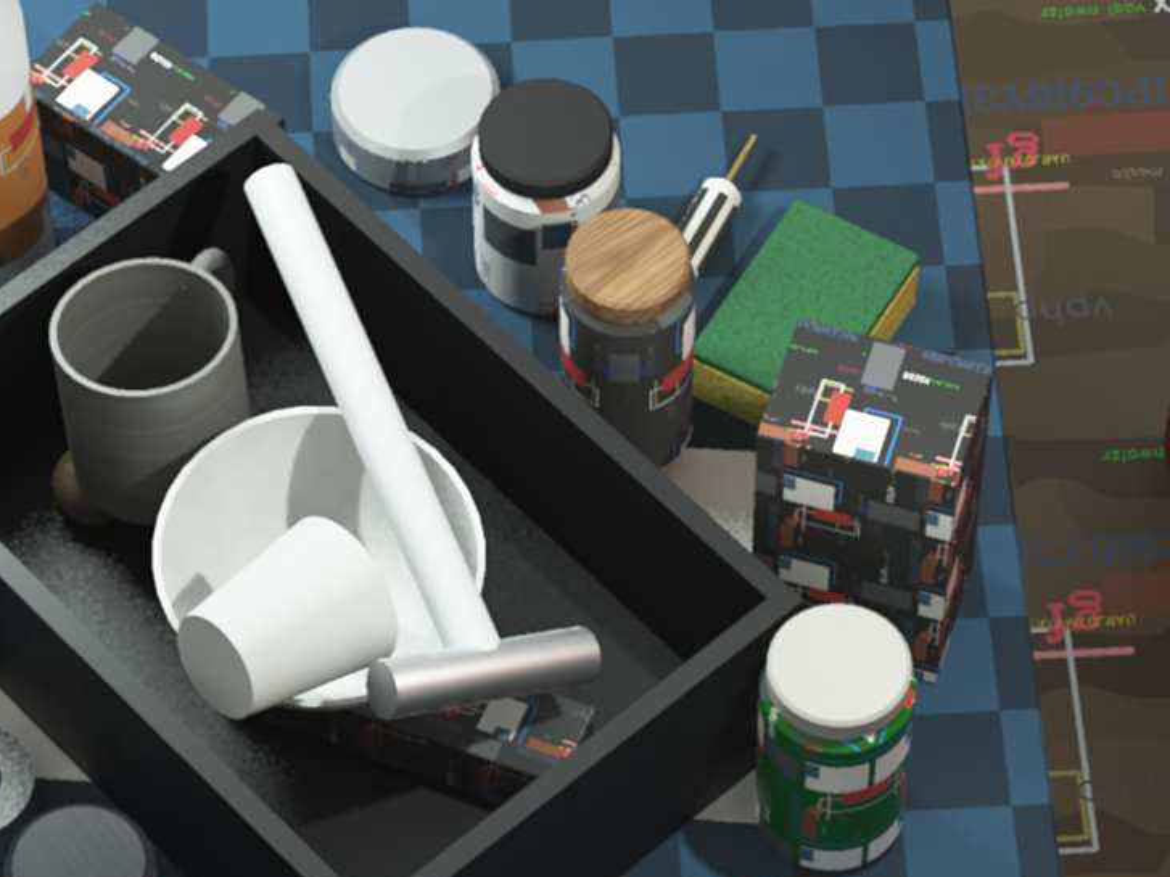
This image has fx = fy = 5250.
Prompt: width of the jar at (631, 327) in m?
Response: ~0.06 meters

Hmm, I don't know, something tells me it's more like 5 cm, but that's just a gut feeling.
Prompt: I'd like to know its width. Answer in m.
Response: ~0.06 meters

